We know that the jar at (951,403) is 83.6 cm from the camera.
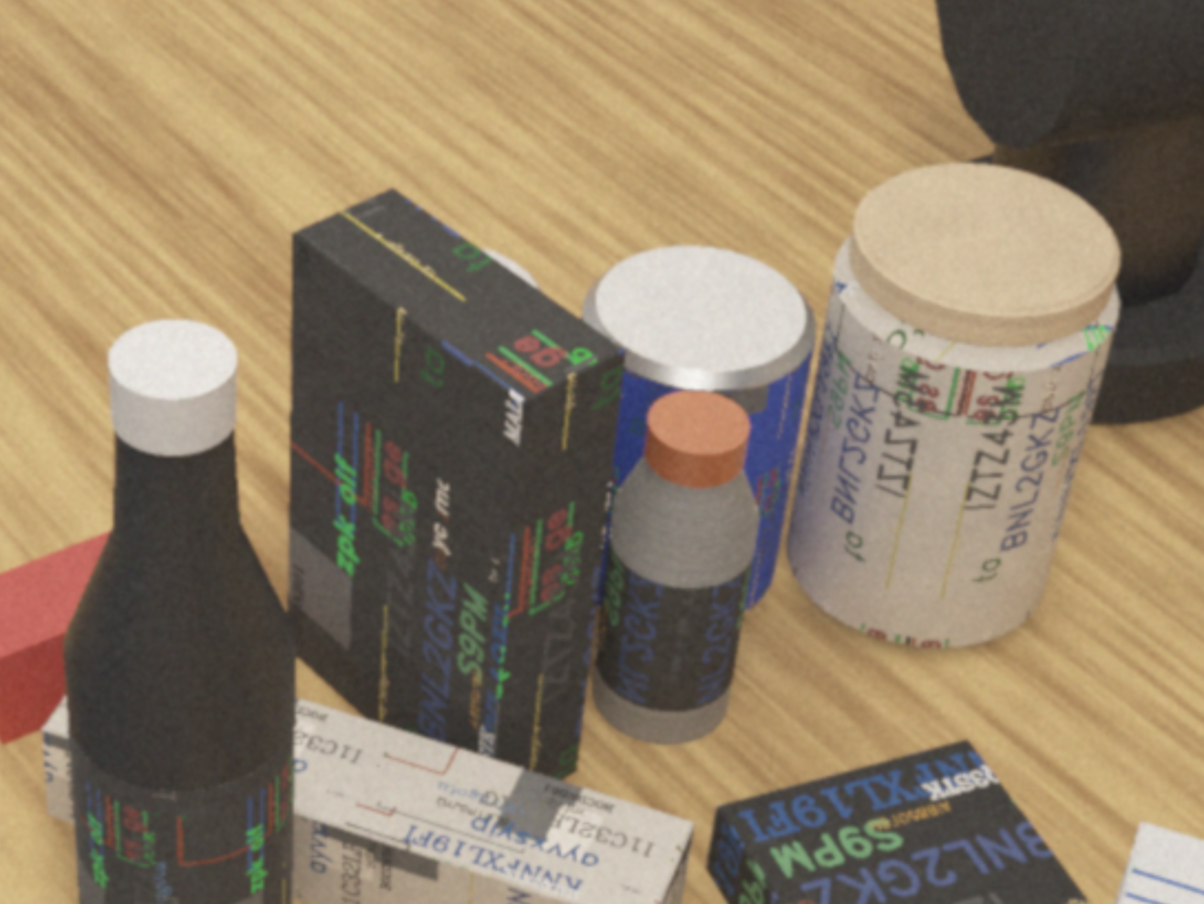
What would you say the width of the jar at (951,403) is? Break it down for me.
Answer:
Distance from the camera = 83.6 cm (from the question)
Endpoints: (816, 378), (1085, 432)
Apparent size = √((1085 - 816)² + (432 - 378)²) = 274 px
Focal length ≈ 2650 px
Physical size = distance from the camera × apparent size / focal length = 83.6 × 274 / 2650 = 8.6 cm
